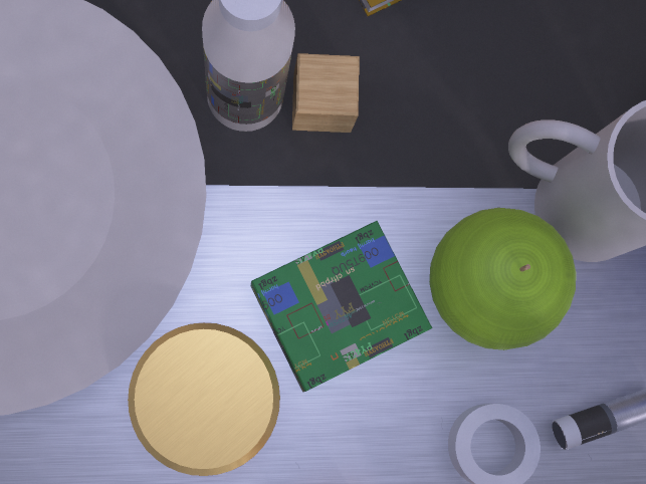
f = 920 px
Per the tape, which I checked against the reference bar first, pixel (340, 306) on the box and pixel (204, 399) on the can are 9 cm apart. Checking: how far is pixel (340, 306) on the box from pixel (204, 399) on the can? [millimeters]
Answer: 90 mm
